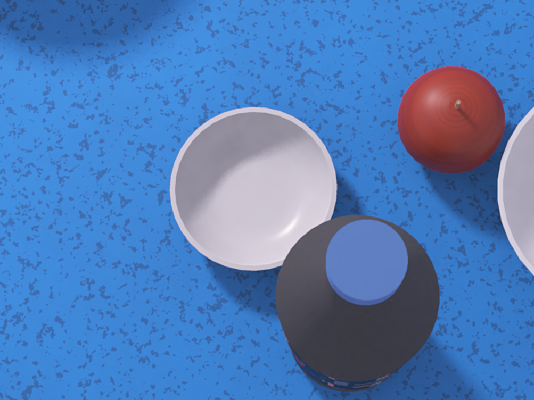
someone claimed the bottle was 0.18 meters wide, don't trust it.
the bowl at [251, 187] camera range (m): 0.743
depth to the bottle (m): 0.44
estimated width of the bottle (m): 0.078
